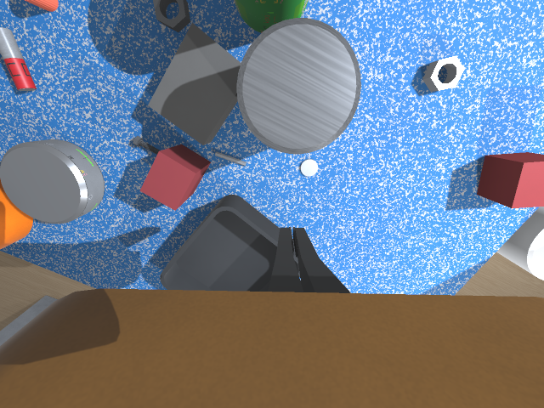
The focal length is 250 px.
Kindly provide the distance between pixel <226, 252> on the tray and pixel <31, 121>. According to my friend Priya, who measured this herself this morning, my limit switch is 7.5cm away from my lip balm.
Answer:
Straight line: 24.6cm.
